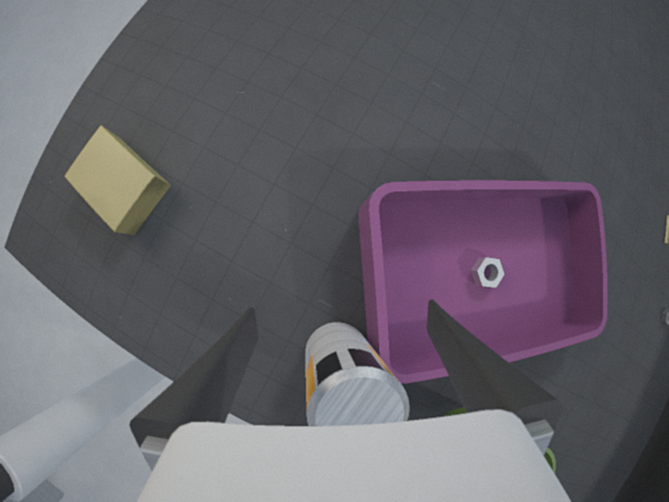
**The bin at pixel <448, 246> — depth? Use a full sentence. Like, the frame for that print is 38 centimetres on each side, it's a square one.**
The distance from the camera to the bin at pixel <448, 246> is 29.7 centimetres.

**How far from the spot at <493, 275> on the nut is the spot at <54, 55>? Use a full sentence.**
Measured point to point, the spot at <493, 275> on the nut and the spot at <54, 55> are 201.7 centimetres apart.

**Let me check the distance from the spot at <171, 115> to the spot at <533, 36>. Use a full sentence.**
Measured point to point, the spot at <171, 115> and the spot at <533, 36> are 43.7 centimetres apart.

